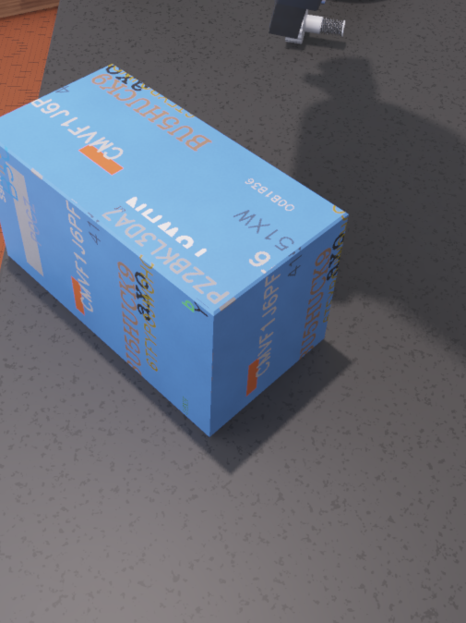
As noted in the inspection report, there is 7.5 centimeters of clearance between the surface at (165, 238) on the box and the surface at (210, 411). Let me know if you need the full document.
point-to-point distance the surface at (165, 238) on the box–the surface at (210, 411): 7.5 centimeters
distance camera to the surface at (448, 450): 34.3 centimeters
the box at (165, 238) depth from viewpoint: 30.2 centimeters
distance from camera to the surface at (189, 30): 55.6 centimeters
